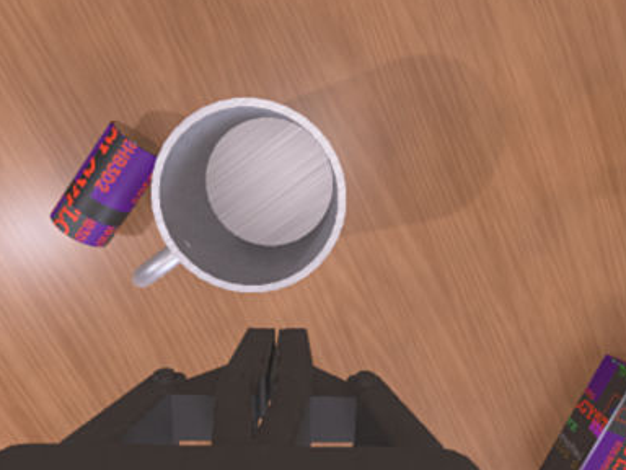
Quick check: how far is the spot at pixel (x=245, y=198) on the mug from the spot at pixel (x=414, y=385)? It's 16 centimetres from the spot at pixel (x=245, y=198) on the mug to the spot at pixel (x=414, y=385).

16 centimetres.

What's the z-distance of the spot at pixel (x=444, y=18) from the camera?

25.3 centimetres.

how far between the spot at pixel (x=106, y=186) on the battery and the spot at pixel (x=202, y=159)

5 centimetres.

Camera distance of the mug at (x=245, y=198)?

26.9 centimetres.

